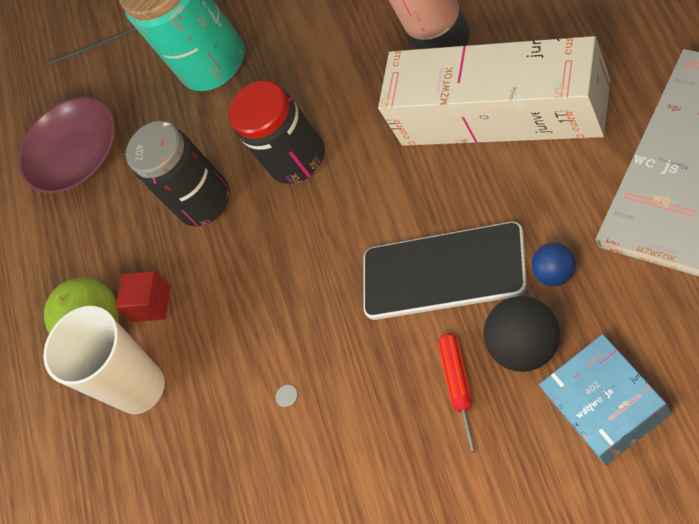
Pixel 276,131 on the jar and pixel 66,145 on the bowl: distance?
0.337 m
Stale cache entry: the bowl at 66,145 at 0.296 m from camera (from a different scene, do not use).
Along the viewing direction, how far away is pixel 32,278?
1.421 m
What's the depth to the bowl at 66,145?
1.486 m
